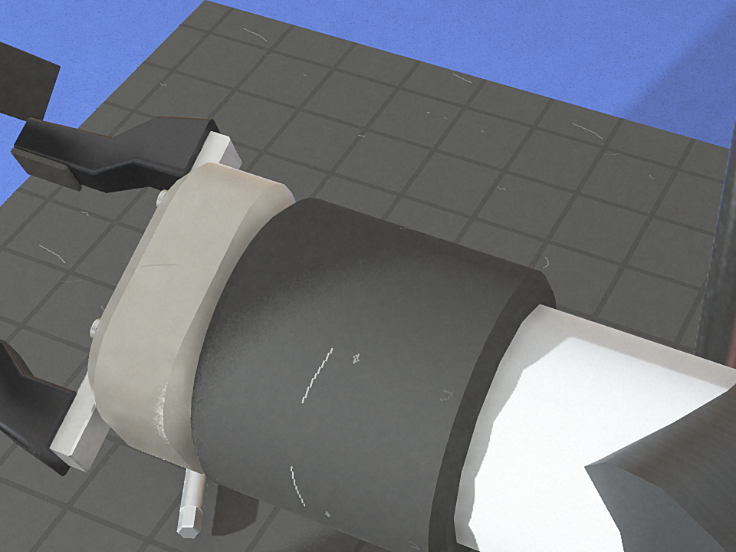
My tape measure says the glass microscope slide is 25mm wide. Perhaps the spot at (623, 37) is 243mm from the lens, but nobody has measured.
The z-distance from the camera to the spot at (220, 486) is 674mm.
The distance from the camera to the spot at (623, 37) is 2404mm.
